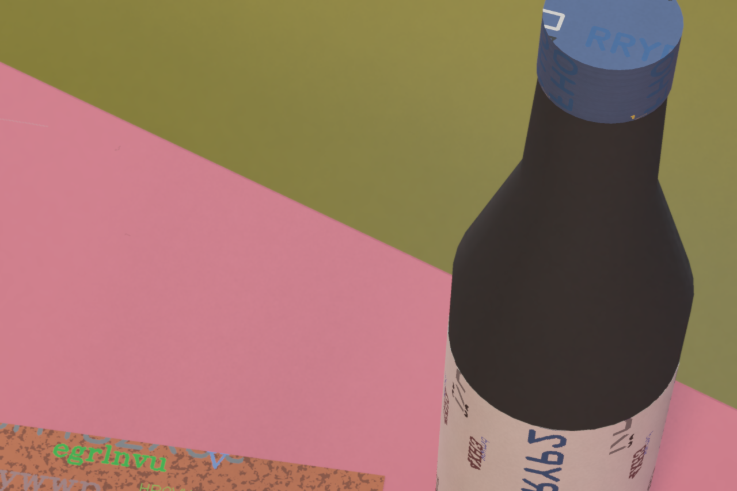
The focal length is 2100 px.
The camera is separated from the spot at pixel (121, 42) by 1614 mm.
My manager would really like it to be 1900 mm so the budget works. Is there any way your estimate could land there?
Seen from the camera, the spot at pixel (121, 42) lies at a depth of 1614 mm.
